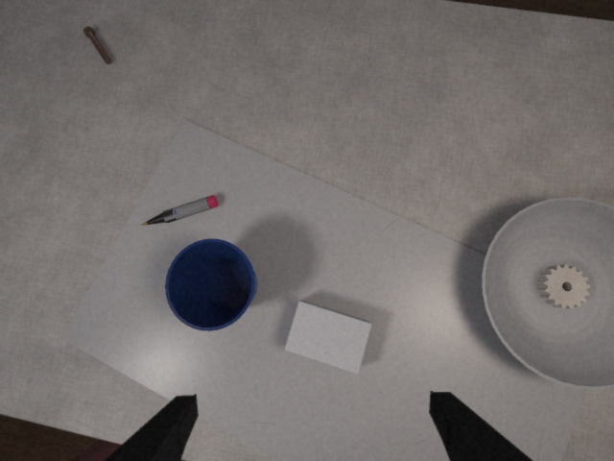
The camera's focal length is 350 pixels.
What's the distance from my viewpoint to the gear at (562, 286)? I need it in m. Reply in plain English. 0.364 m.
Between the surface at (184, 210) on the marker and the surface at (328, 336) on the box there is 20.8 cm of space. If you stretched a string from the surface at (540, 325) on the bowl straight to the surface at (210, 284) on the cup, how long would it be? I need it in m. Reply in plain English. Straight line: 0.35 m.
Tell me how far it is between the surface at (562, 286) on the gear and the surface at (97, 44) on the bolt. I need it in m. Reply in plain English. It comes to 0.611 m.
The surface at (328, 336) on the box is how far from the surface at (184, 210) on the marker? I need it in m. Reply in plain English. That's given as 0.208 m.
